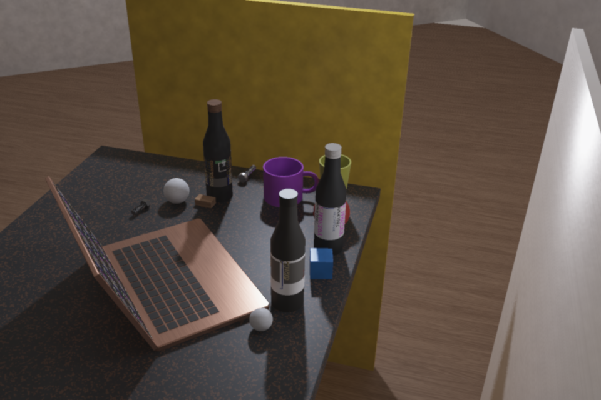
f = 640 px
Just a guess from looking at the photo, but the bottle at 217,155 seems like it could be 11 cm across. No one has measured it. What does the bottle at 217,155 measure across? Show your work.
Distance from the camera ≈ 139.5 cm
Edges: (203, 151), (230, 150)
Size in the image = √((230 - 203)² + (151 - 150)²) = 27 px
Physical size = distance from the camera × size in the image / focal length = 139.5 × 27 / 640 = 5.9 cm
